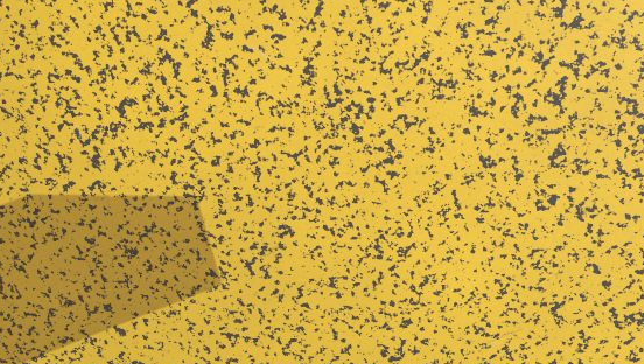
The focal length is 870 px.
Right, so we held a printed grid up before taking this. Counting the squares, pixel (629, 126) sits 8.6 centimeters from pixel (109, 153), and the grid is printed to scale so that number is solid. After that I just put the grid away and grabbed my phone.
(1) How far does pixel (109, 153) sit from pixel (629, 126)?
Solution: 8.6 centimeters
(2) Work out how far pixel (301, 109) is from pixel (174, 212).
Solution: 3.1 centimeters
